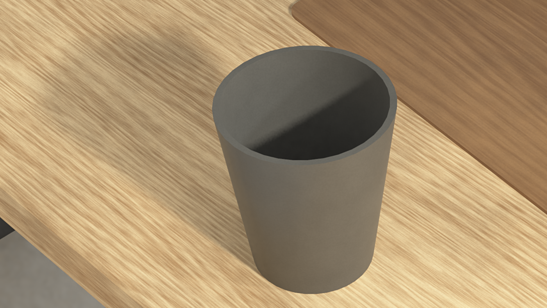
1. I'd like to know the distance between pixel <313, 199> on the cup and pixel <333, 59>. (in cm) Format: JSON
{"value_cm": 7.2}
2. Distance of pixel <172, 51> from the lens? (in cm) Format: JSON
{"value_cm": 94.4}
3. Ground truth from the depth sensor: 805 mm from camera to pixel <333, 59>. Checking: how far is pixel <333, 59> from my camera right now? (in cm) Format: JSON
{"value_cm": 80.5}
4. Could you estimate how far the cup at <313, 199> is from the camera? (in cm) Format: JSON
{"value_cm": 76.6}
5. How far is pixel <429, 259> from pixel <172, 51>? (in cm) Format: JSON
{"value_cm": 20.2}
